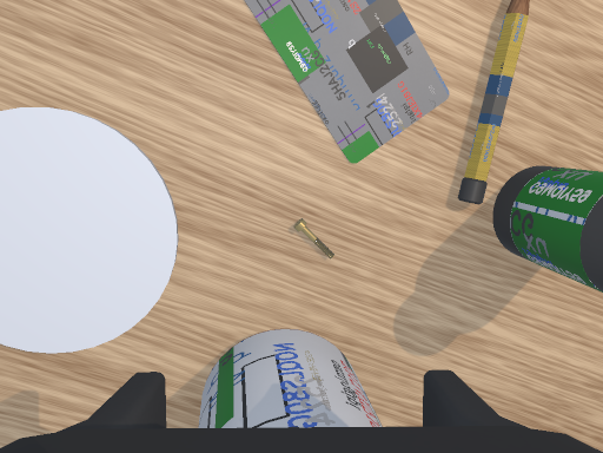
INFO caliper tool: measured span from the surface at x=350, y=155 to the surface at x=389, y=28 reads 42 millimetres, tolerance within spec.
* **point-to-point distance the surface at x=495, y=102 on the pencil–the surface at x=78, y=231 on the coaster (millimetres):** 140
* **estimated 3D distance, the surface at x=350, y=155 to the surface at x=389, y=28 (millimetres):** 42
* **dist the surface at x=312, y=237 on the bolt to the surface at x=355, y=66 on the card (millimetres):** 58
